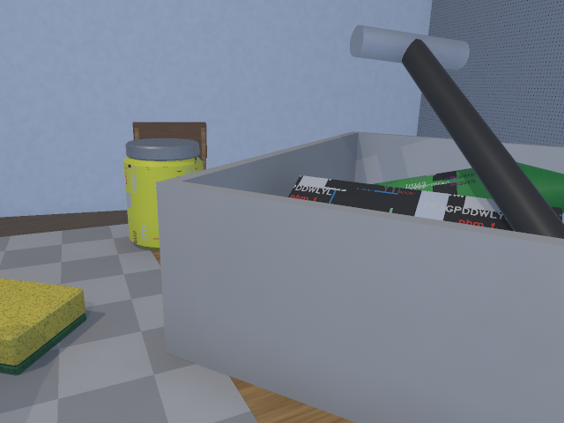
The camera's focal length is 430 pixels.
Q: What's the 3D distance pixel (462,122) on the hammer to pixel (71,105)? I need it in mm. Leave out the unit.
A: 3617
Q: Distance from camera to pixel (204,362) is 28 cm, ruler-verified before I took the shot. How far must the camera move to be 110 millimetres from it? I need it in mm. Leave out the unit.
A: 170
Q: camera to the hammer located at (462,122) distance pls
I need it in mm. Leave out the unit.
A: 313
